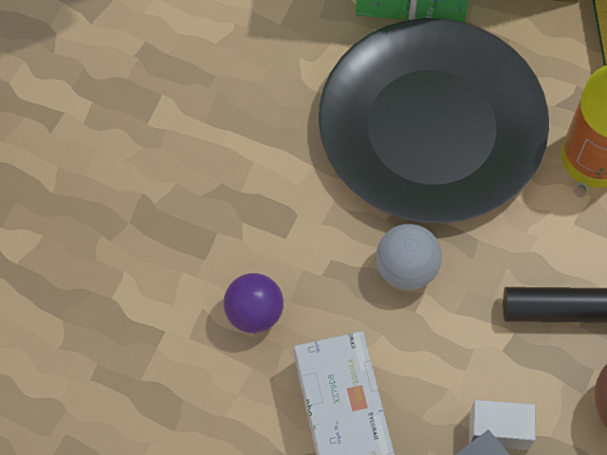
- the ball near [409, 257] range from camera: 88.4 centimetres
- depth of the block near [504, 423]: 85.3 centimetres
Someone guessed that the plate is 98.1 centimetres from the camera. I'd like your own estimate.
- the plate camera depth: 97.1 centimetres
